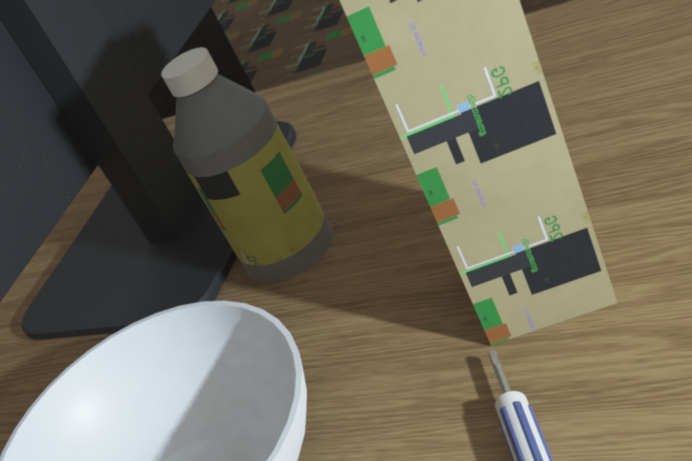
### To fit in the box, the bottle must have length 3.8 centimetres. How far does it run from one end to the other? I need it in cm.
15.2 cm.

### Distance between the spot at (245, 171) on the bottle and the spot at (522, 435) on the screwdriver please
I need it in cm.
22.6 cm.

